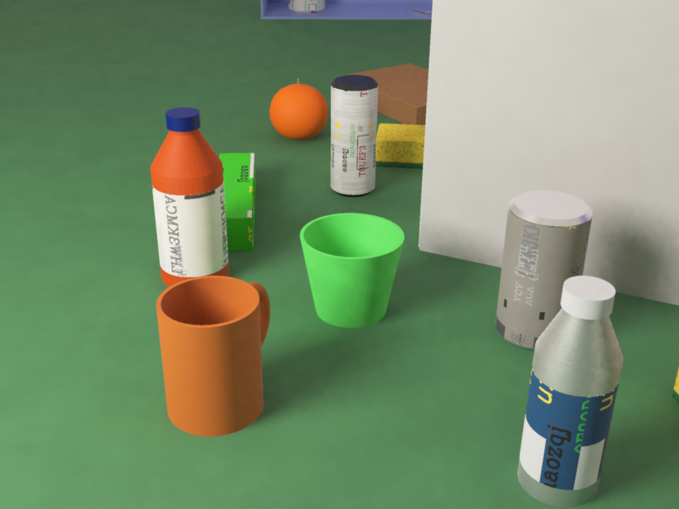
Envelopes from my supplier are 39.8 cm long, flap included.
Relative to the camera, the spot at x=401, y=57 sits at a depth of 157.5 cm.
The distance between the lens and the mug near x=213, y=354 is 57.3 cm.
